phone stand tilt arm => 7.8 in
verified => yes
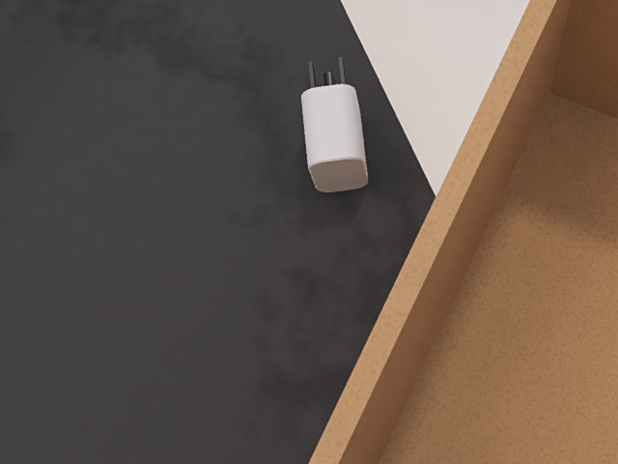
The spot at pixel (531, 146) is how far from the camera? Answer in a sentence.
The spot at pixel (531, 146) has a depth from the camera of 16.8 in.
